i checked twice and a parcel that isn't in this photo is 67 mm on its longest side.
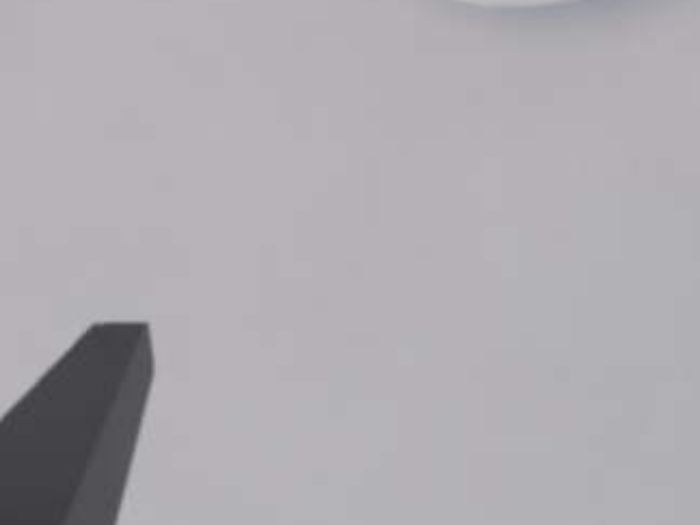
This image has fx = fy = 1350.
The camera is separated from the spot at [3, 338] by 366 mm.
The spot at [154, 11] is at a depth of 339 mm.
